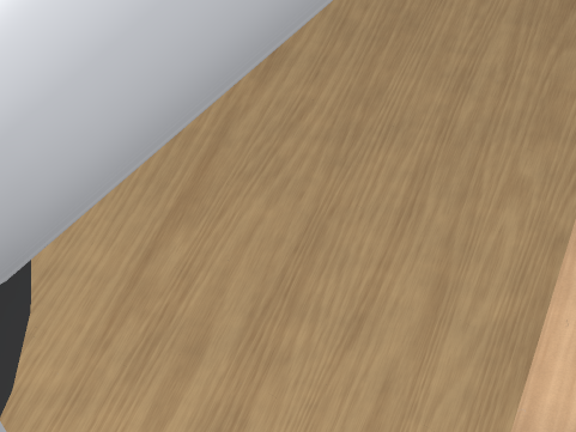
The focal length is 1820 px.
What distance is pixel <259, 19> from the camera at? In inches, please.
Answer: 11.5 in
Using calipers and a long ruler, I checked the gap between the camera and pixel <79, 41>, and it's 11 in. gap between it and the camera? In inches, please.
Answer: 11 in
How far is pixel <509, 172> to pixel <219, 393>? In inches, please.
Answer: 19.8 in
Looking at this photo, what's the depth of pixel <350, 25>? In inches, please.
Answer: 97.1 in
